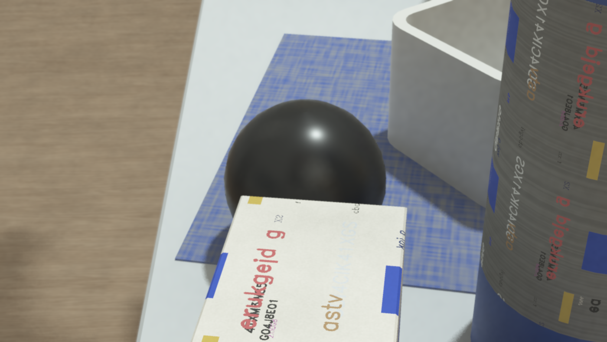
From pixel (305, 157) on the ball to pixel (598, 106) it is 0.125 meters.
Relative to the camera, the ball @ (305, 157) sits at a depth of 0.334 meters.
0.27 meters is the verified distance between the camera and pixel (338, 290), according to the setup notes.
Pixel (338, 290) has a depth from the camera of 0.27 meters.
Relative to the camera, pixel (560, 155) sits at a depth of 0.255 meters.
